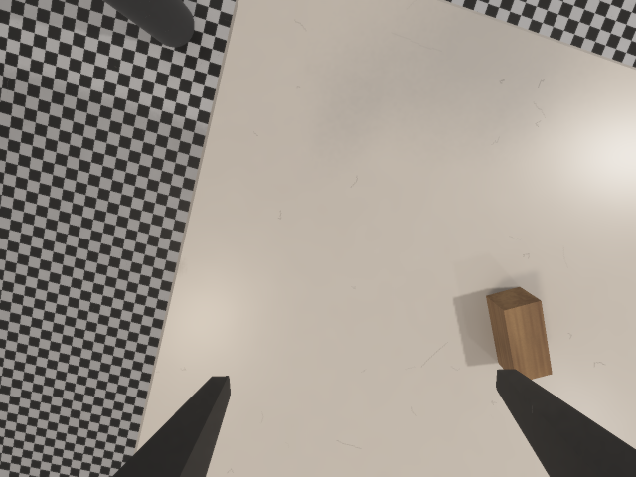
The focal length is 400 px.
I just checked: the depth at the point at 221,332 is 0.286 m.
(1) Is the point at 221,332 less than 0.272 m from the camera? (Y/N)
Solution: N
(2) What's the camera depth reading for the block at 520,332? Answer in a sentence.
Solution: It's 0.265 m away.
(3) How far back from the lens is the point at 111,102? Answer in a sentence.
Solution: The camera is 0.986 m from the point at 111,102.
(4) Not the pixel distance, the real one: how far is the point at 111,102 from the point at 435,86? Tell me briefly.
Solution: Straight line: 0.971 m.
